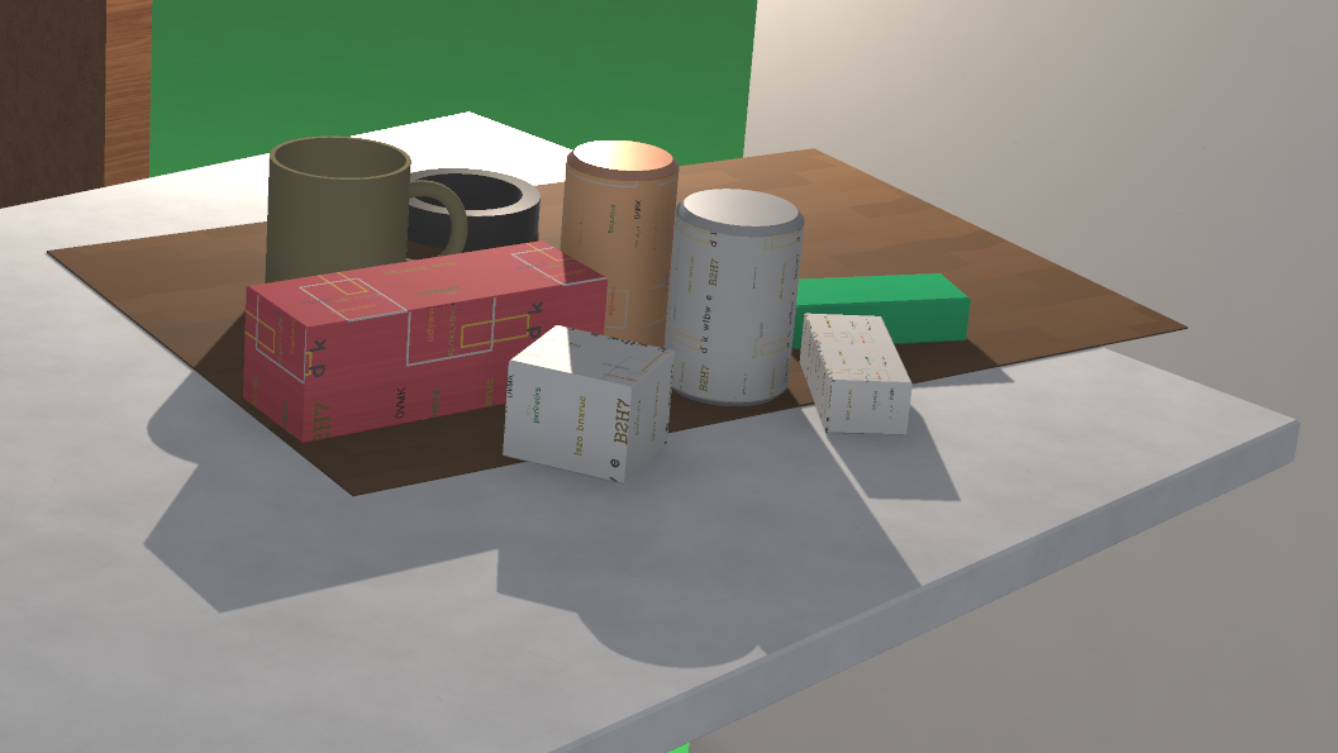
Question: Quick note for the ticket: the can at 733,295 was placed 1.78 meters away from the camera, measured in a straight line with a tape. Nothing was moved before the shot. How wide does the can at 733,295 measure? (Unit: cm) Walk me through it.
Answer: Distance = 178.0 cm (given)
Edge pixels: (670, 291), (795, 304)
Size in the image = √((795 - 670)² + (304 - 291)²) = 126 px
Focal length ≈ 2770 px
Real size = distance × size in the image / focal length = 178.0 × 126 / 2770 = 8.1 cm
